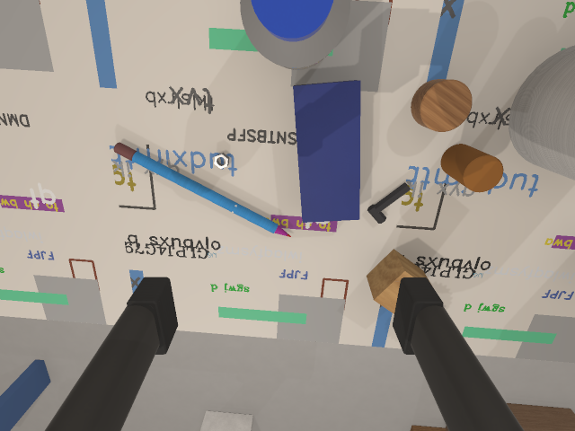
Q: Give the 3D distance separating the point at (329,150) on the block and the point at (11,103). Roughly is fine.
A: 0.23 m.
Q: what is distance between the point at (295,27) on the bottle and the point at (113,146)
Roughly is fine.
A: 0.18 m.
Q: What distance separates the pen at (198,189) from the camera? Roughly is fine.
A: 0.24 m.
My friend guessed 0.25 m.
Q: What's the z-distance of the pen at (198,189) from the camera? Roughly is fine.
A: 0.24 m.
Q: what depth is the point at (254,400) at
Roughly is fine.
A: 1.65 m.
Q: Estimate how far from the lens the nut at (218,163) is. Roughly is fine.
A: 0.24 m.
